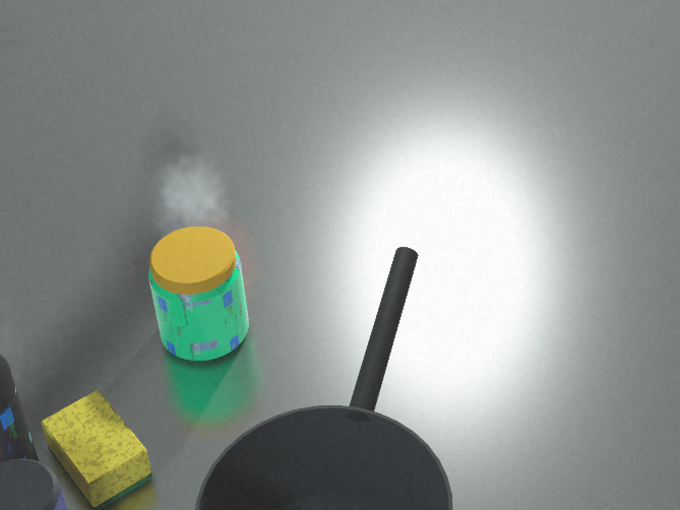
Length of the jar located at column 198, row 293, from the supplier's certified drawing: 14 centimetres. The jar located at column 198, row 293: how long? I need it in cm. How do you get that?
Physical span = 14.0 cm (your figure)
There's nothing to calculate: the length is 14.0 cm.
